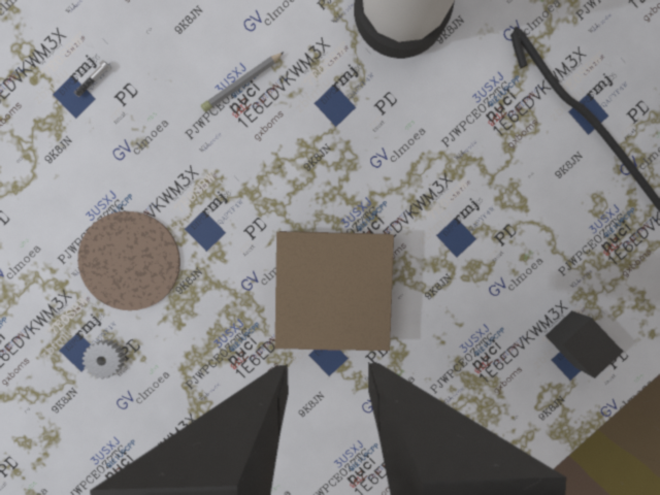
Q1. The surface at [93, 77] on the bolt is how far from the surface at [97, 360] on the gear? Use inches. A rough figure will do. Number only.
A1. 11

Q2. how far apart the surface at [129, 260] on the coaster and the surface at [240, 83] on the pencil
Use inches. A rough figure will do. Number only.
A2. 8

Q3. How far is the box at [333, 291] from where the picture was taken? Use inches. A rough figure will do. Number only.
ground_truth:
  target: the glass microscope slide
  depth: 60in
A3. 12

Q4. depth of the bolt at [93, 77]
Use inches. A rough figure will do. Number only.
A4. 13

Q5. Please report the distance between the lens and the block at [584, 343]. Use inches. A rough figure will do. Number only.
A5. 13

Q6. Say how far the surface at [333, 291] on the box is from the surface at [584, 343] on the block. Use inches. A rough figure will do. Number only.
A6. 10

